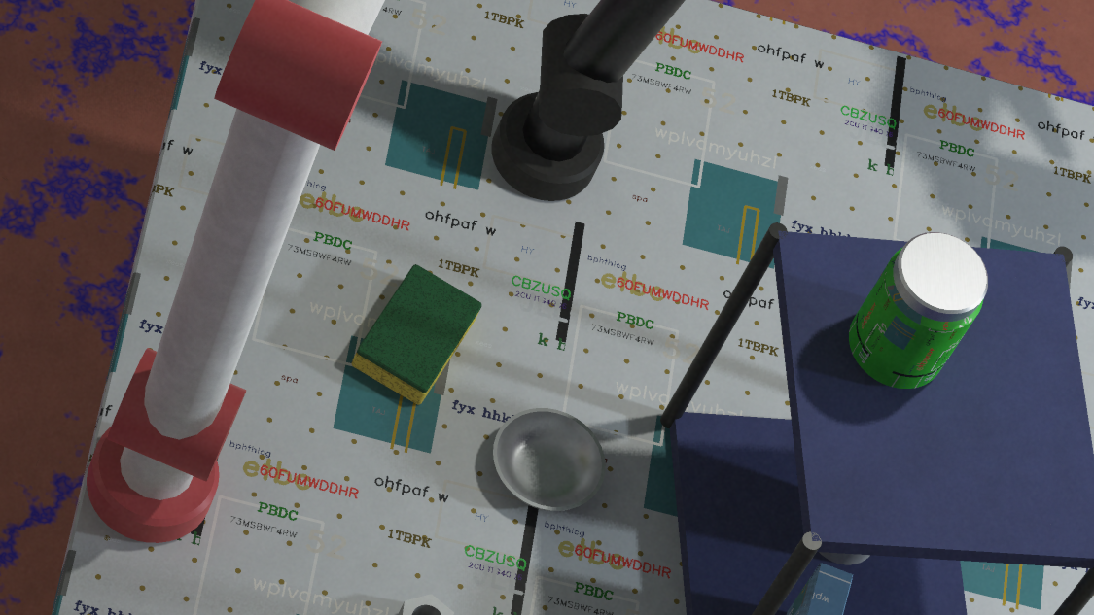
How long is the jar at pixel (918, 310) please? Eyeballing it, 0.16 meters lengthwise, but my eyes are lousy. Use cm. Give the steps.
Depth ≈ 306.6 cm
Edges: (873, 378), (963, 242)
Apparent span = √((963 − 873)² + (378 − 242)²) = 163 px
Focal length ≈ 4290 px
True span = depth × apparent span / focal length = 306.6 × 163 / 4290 = 11.6 cm
